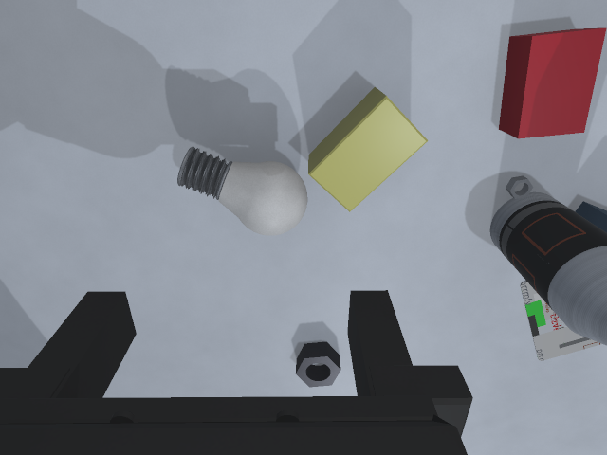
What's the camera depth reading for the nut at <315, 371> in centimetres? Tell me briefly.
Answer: About 32.7 cm.
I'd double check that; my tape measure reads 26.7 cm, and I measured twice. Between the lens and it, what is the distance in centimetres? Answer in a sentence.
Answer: It's 26.7 cm.
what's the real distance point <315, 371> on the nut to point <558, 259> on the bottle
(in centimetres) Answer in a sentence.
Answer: It comes to 16.7 cm.
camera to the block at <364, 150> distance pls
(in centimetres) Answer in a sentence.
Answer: The camera is 16.9 cm from the block at <364, 150>.
